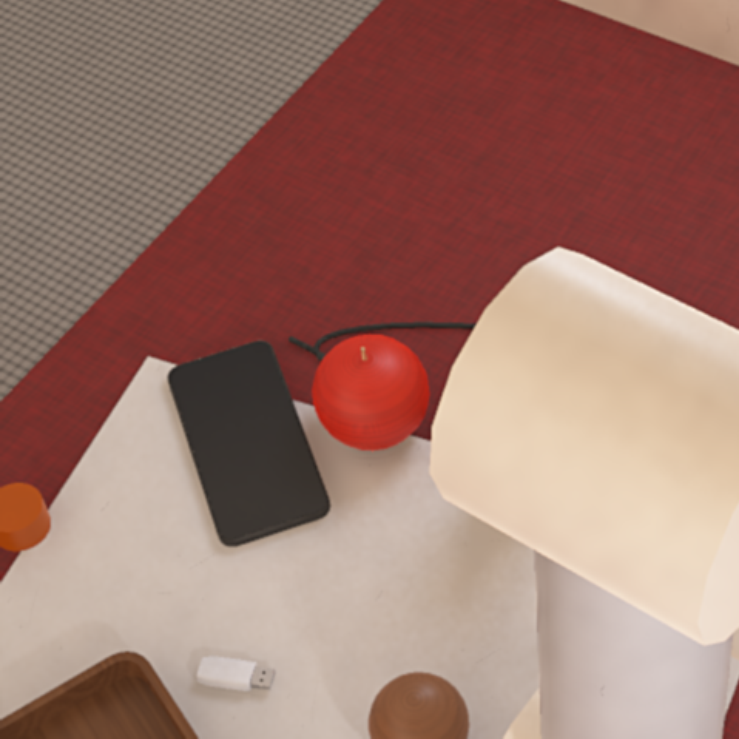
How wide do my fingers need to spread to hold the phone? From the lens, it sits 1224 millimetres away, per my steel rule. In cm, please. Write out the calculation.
Depth = 122.4 cm (your figure)
Endpoints: (194, 460), (301, 424)
Size in the image = √((301 − 194)² + (460 − 424)²) = 113 px
Focal length ≈ 1920 px
True size = depth × size in the image ÷ focal length = 122.4 × 113 ÷ 1920 = 7.2 cm
